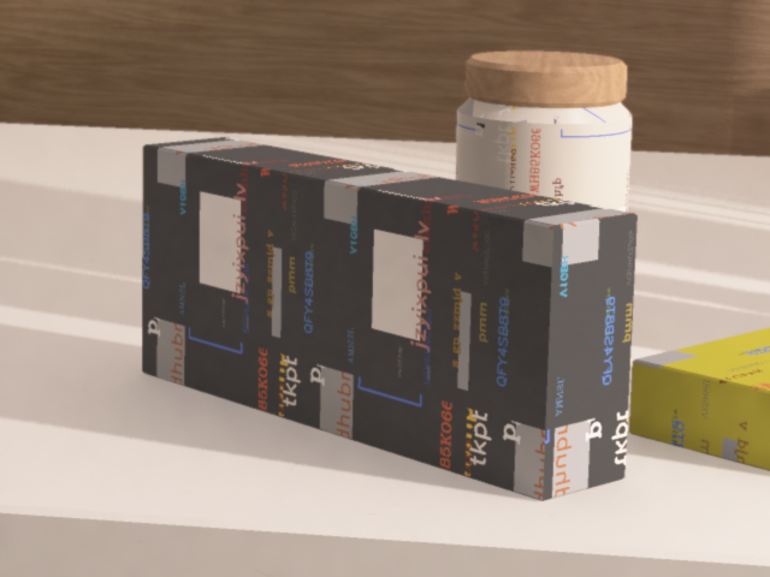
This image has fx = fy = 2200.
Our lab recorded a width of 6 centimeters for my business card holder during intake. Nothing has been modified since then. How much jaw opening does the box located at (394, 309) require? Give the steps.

Distance from the camera ≈ 73.3 cm
Opposite edges: (359, 441), (409, 173)
Apparent size = √((409 - 359)² + (441 - 173)²) = 273 px
Actual size = distance from the camera × apparent size / focal length = 73.3 × 273 / 2200 = 9.1 cm
